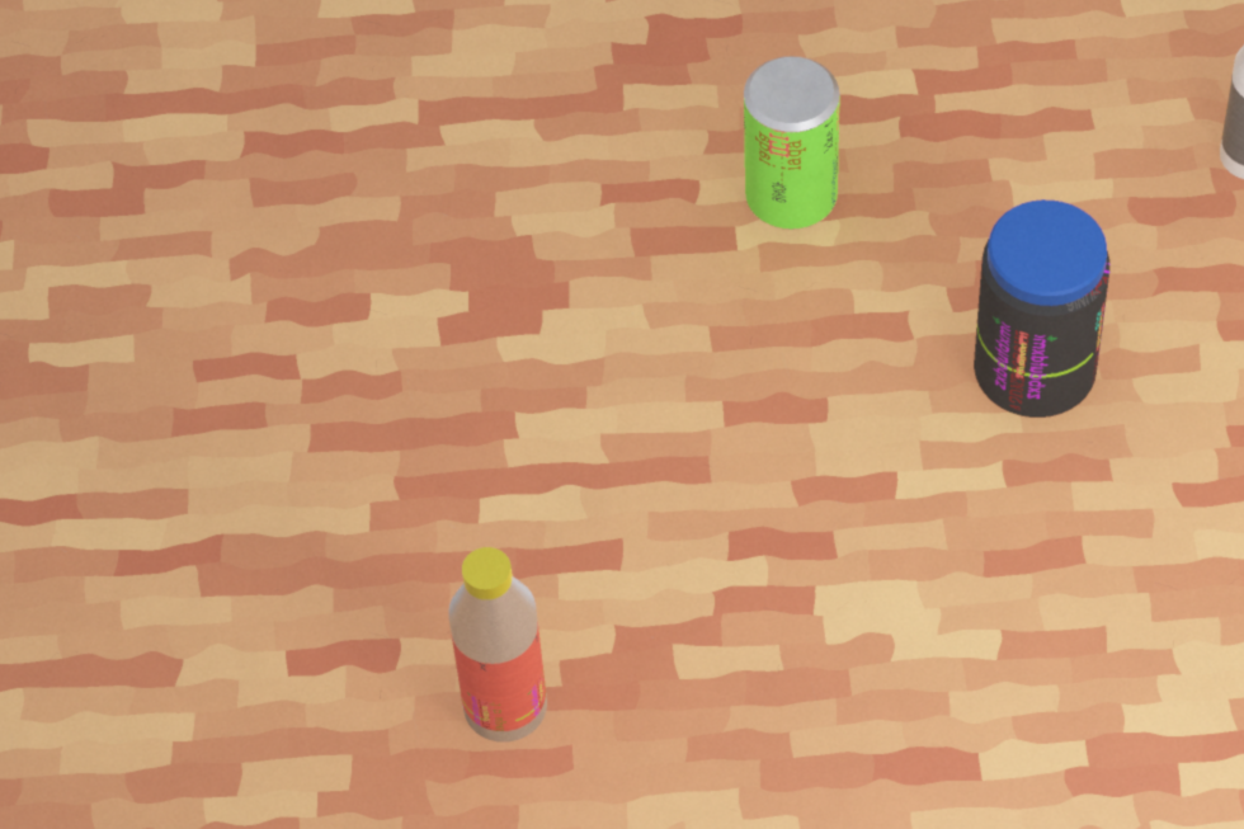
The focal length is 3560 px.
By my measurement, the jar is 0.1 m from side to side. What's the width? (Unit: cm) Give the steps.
Physical size = 10.0 cm (your figure)
Answer: 10.0 cm
